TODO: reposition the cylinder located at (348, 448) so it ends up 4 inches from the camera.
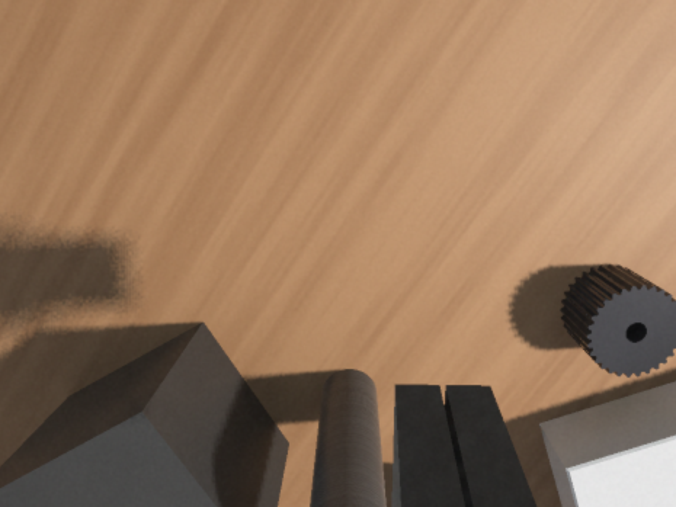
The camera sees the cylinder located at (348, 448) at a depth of 6 inches.
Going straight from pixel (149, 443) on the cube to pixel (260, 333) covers 2 inches.
